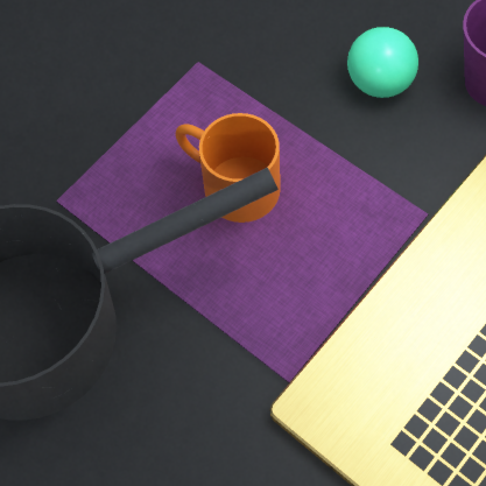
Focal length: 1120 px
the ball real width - 3 inches.
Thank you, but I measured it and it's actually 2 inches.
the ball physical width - 2 inches.
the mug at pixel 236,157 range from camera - 33 inches.
